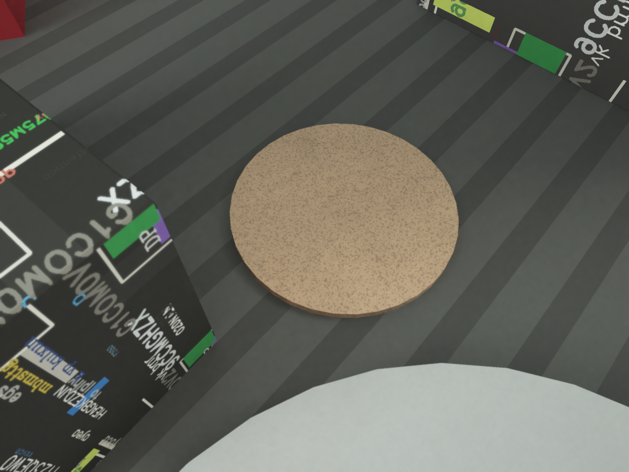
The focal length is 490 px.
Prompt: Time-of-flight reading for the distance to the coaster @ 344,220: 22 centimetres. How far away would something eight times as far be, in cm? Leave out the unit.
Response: 176

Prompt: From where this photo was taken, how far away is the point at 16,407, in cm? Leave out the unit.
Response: 11.4

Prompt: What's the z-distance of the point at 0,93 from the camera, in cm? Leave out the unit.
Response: 12.7

